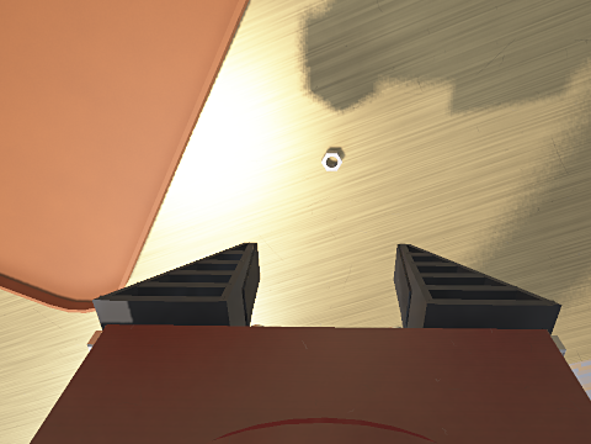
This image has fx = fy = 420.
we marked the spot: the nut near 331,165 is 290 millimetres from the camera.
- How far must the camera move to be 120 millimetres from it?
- 170 millimetres
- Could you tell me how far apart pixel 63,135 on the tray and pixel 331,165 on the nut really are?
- 179 millimetres
